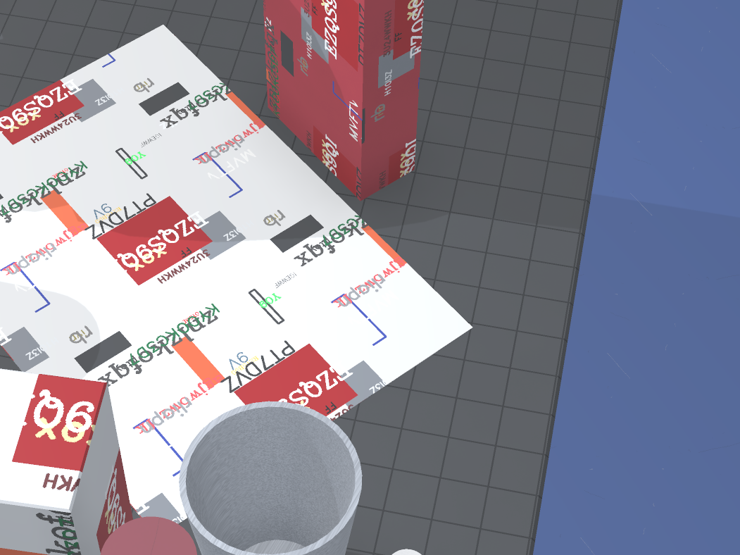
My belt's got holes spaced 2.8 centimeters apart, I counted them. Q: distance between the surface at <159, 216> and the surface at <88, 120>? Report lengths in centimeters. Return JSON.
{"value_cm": 8.8}
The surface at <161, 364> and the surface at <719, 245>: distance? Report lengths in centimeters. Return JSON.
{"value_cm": 115.9}
